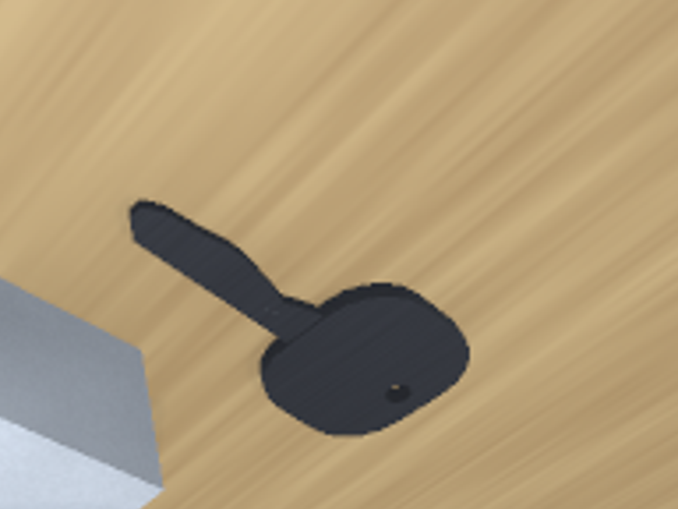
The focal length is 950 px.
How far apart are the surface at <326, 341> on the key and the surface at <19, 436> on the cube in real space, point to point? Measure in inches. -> A straight line from the surface at <326, 341> on the key to the surface at <19, 436> on the cube would be 2 inches long.
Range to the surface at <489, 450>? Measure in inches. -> In camera coordinates, the surface at <489, 450> has a depth of 6.8 inches.
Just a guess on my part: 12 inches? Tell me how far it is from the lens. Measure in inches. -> The surface at <489, 450> is at a depth of 6.8 inches.
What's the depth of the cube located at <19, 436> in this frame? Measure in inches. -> The camera sees the cube located at <19, 436> at a depth of 4.1 inches.
